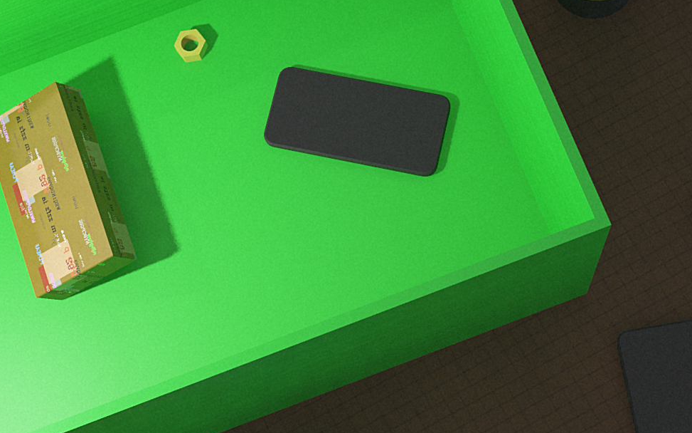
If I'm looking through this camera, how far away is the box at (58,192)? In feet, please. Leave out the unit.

4.1

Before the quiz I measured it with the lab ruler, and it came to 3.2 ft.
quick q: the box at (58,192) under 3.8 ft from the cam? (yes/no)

Yes

